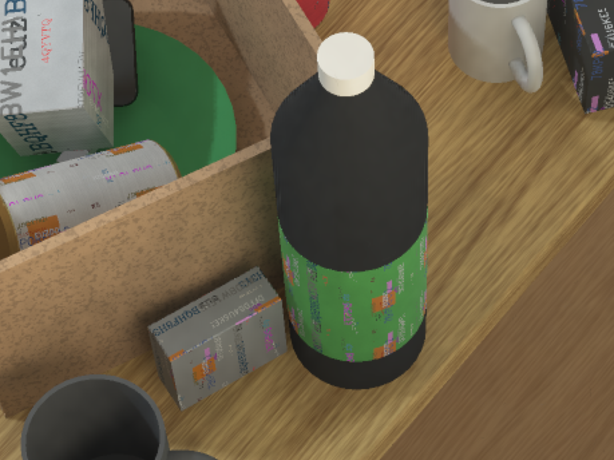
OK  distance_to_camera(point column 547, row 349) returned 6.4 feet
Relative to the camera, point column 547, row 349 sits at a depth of 6.4 feet.
